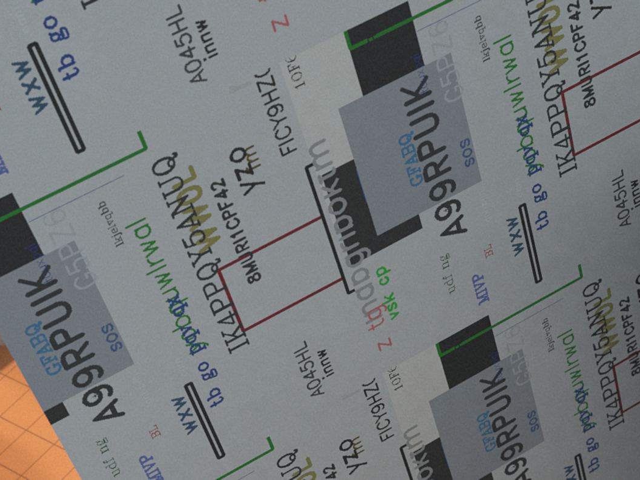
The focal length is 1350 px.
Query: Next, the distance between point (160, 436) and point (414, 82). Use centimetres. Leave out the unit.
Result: 7
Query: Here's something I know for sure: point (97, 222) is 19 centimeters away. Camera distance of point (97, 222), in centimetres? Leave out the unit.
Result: 19
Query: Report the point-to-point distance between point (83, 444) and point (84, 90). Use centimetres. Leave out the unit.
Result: 6
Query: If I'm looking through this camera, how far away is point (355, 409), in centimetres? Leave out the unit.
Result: 23
